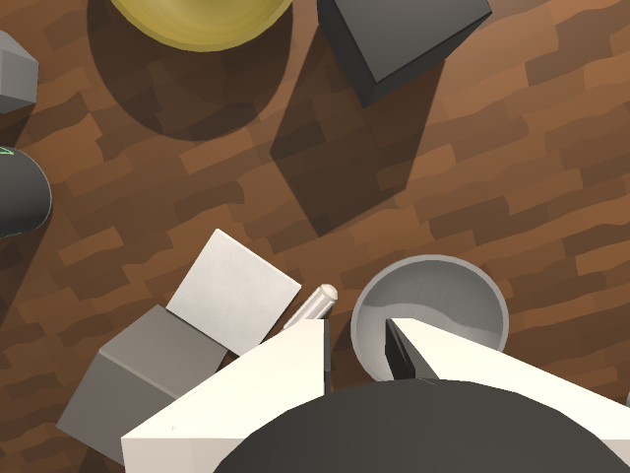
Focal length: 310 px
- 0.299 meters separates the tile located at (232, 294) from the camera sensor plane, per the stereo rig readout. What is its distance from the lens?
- 0.299 meters.
